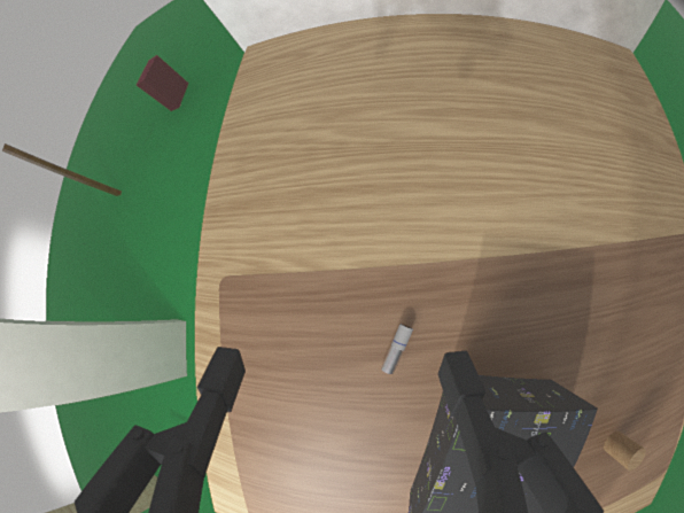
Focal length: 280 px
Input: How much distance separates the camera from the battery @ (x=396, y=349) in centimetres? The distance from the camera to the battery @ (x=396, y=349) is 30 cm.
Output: 30 cm
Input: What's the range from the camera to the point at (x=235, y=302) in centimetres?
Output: 37.9 cm
